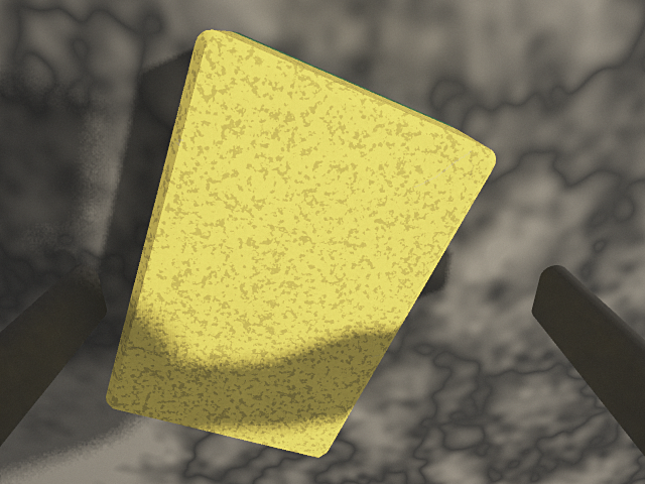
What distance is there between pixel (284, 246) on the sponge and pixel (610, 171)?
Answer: 87 mm
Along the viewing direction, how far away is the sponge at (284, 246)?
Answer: 83 mm
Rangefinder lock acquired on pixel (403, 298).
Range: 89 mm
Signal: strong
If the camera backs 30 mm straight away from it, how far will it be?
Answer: 119 mm
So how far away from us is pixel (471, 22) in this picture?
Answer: 92 mm
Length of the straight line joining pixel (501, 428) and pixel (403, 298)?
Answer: 91 mm
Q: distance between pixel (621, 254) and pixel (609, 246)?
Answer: 5 mm
